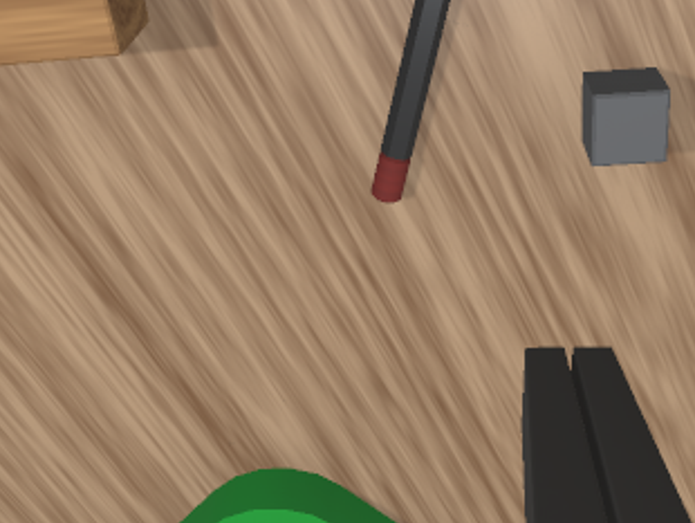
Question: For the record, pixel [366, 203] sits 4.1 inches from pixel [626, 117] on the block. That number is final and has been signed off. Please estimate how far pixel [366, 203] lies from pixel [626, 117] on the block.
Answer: 4.1 inches.

